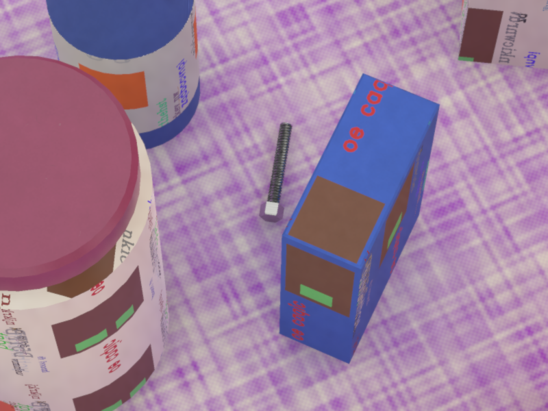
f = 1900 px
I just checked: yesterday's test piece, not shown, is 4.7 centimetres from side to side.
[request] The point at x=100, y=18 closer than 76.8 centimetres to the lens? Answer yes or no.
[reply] Yes
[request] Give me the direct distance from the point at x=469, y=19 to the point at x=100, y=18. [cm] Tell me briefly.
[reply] Just about 15 centimetres.
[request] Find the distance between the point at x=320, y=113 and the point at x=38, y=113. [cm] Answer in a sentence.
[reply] It comes to 18.3 centimetres.
